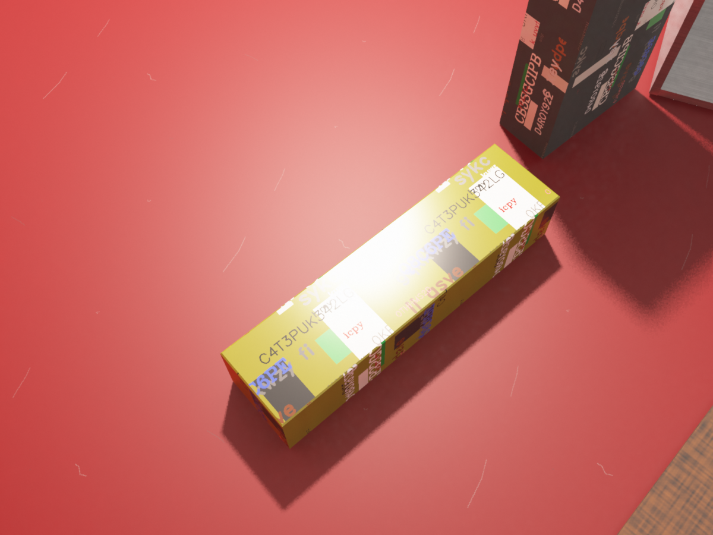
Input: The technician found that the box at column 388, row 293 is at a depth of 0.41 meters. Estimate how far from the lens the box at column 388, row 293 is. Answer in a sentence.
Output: It's 0.41 meters.
